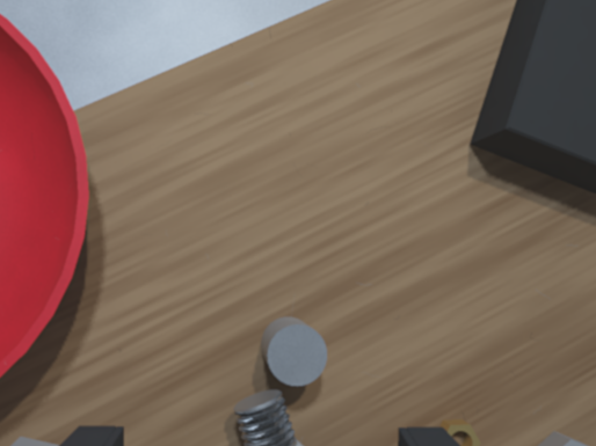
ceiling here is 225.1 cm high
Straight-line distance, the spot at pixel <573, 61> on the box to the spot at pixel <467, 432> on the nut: 13.6 cm.
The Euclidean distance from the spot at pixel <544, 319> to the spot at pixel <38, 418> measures 18.7 cm.
